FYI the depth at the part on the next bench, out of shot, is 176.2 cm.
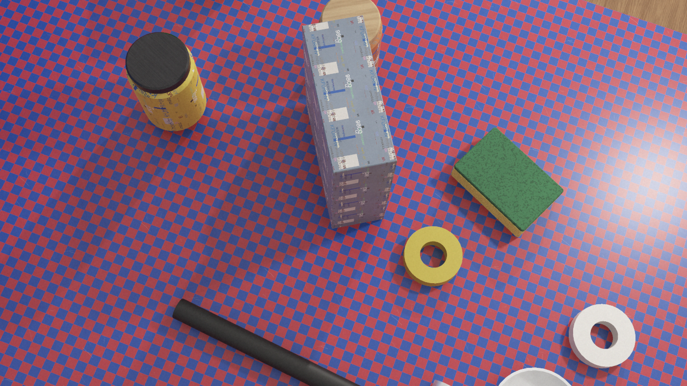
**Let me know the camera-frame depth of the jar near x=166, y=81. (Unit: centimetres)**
95.2 cm

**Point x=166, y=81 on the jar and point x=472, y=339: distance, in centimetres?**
45.8 cm

